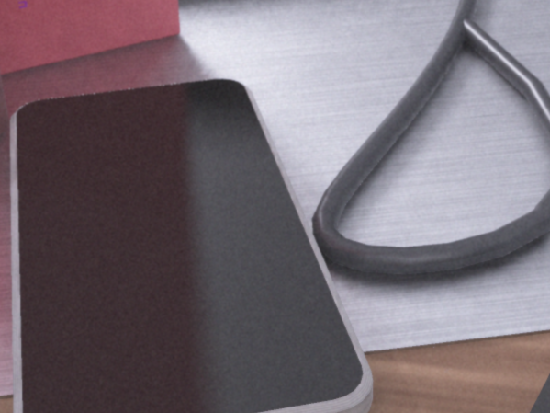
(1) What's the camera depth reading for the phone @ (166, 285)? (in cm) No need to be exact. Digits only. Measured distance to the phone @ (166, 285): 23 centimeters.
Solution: 23
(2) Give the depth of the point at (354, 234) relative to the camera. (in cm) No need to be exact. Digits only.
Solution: 26
